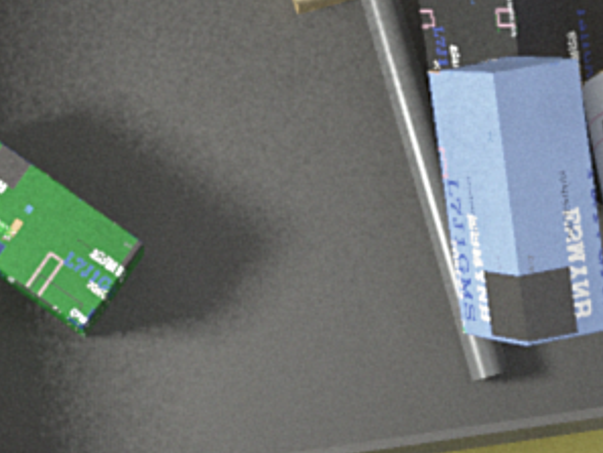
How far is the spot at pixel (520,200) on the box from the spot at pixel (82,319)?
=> 1 ft
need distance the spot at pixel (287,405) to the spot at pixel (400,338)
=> 0.3 ft
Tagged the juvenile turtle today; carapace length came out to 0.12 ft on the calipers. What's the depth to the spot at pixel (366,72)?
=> 9.4 ft
